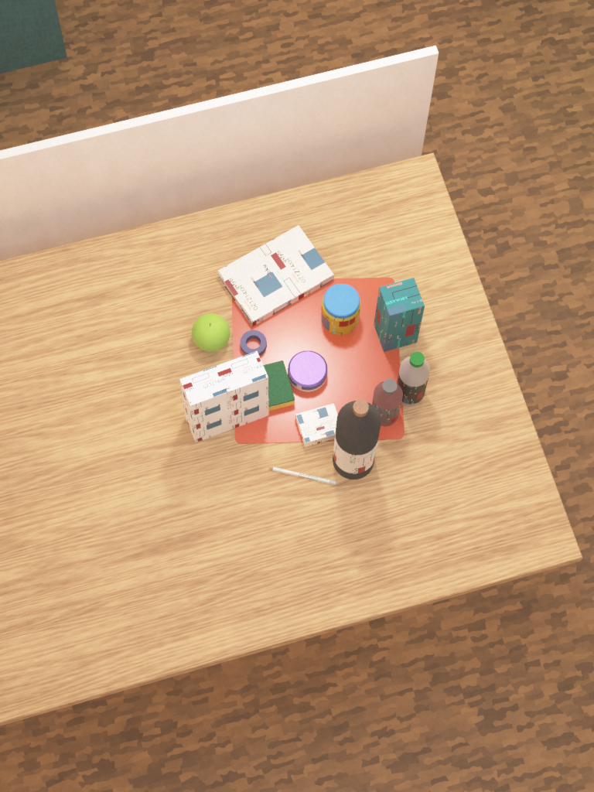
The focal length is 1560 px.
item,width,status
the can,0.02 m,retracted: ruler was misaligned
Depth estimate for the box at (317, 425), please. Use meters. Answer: 3.29
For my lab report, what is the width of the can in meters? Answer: 0.08
